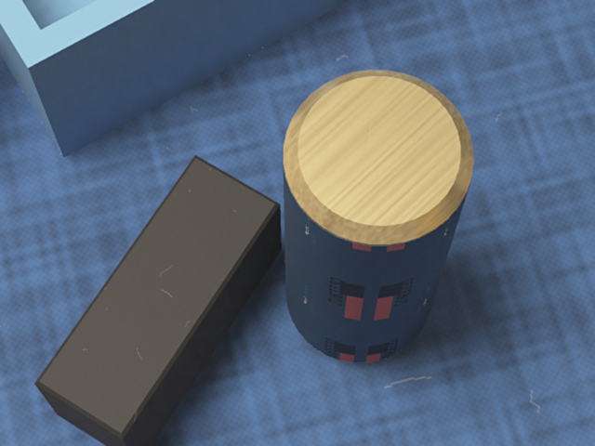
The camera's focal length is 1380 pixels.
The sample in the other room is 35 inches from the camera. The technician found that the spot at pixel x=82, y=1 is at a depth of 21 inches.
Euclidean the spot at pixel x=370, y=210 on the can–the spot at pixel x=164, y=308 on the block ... 4 inches
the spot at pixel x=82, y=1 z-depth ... 21 inches
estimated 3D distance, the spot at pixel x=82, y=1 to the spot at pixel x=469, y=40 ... 6 inches
